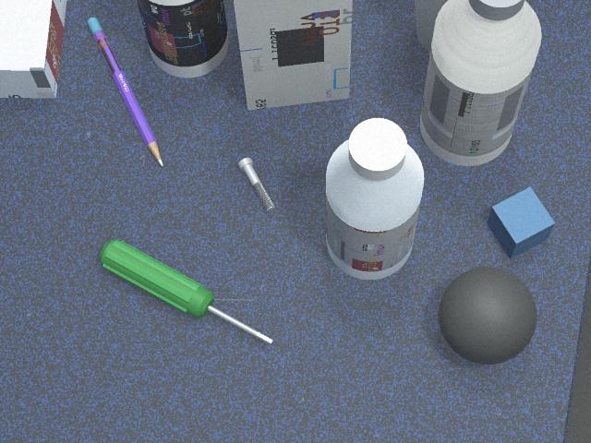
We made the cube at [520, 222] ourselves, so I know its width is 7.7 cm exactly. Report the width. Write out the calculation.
Actual size = 7.7 cm (given)
No estimate is needed, so the answer is 7.7 cm.
